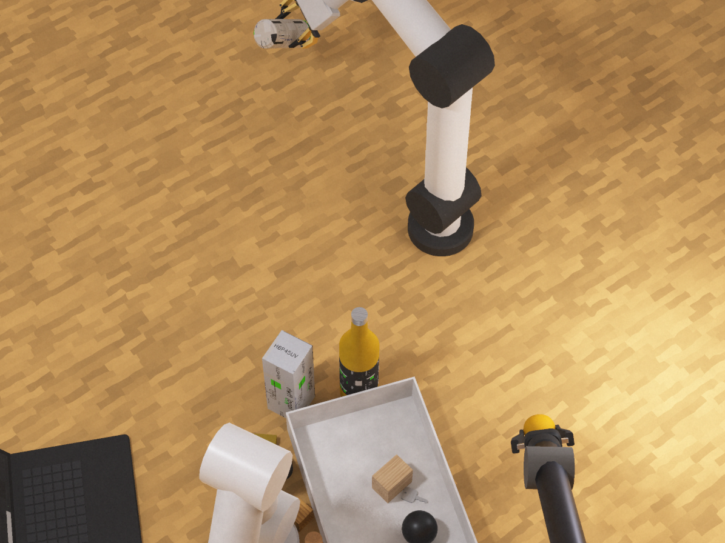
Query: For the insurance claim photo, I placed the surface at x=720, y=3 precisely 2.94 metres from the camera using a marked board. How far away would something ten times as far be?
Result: It works out to 29.4 metres.
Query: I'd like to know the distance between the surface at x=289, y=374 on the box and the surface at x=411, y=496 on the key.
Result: I get 0.3 metres.
